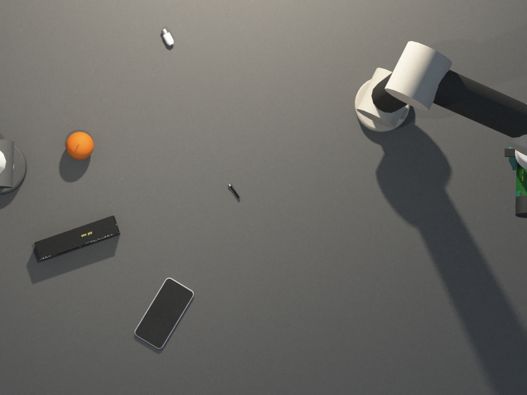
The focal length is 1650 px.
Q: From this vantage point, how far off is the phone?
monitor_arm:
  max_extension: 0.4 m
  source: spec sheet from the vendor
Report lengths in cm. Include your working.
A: Actual size ≈ 7.6 cm
Edges: (150, 305), (178, 321)
Apparent size = √((178 - 150)² + (321 - 305)²) = 32 px
Distance from the camera = focal length × actual size / apparent size = 1650 × 7.6 / 32 = 391.9 cm
